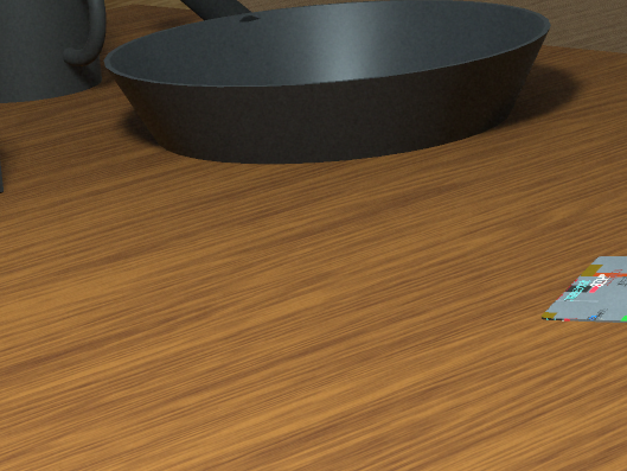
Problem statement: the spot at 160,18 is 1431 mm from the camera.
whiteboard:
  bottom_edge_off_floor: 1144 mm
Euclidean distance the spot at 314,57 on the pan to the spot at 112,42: 217 mm.
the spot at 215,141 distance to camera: 1033 mm.
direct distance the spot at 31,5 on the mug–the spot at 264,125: 234 mm.
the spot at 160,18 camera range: 1431 mm.
